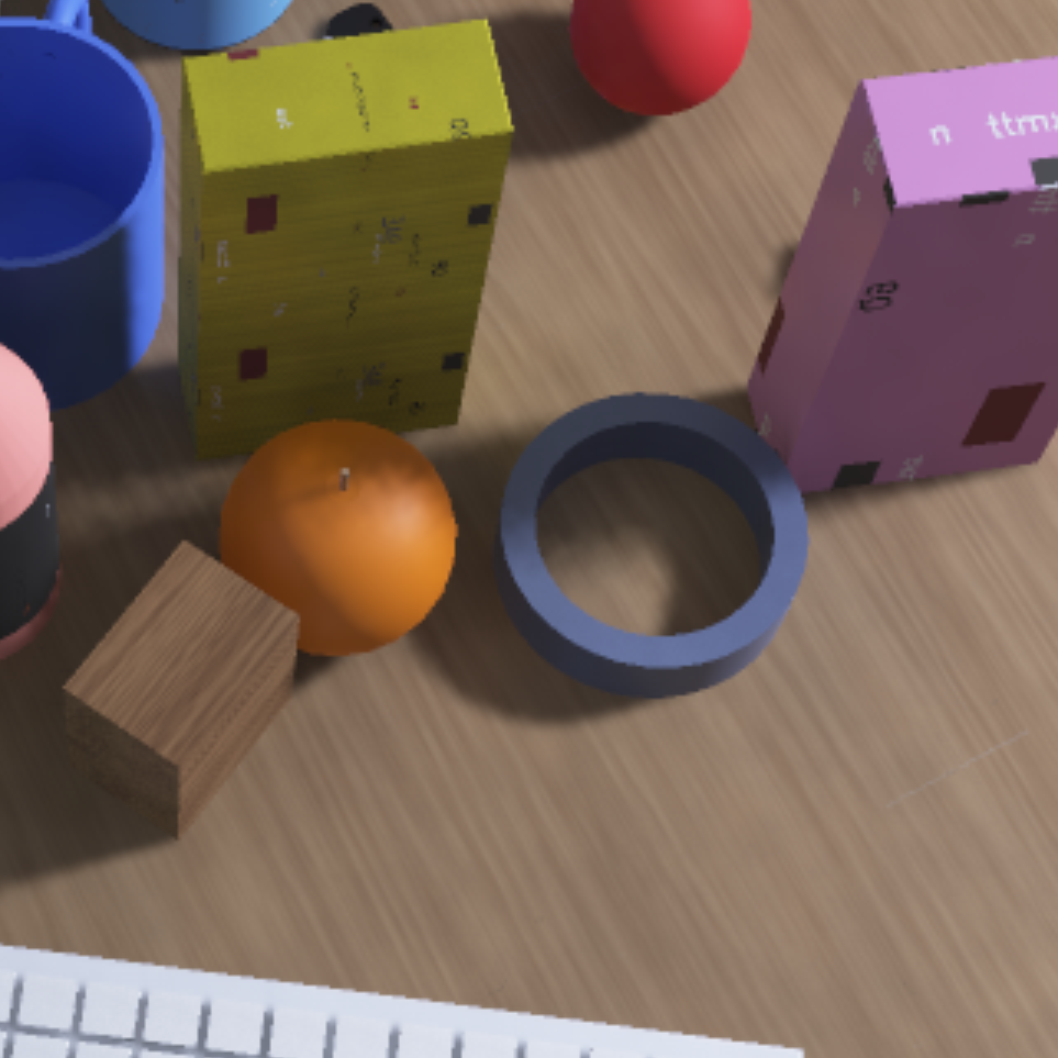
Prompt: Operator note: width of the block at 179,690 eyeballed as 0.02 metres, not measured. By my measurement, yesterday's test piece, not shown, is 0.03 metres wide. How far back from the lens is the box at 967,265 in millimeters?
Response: 847 mm.

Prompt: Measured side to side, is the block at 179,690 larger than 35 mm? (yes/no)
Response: Yes.

